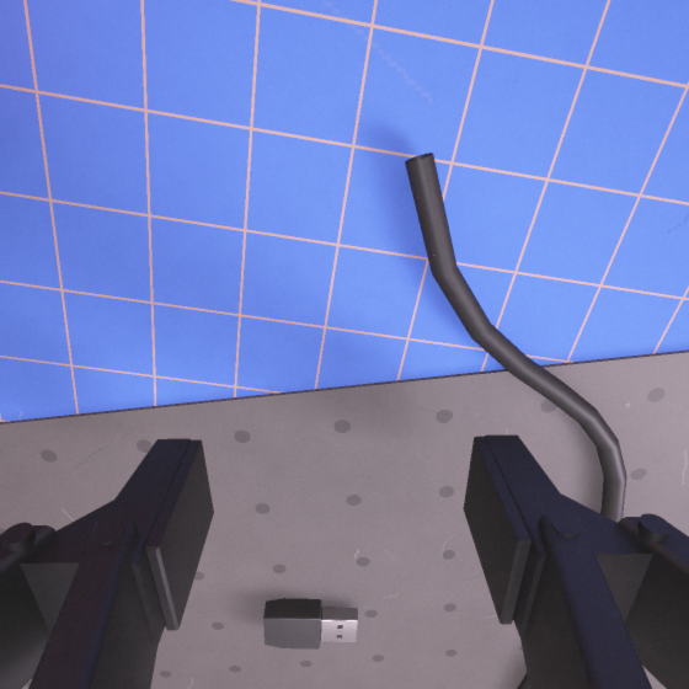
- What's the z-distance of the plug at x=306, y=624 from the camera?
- About 15.2 cm
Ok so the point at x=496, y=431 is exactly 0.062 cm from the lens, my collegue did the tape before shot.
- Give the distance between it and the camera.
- About 12.5 cm, going by the photo. Is 0.062 cm a typo?
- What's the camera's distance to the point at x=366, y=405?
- About 12.1 cm
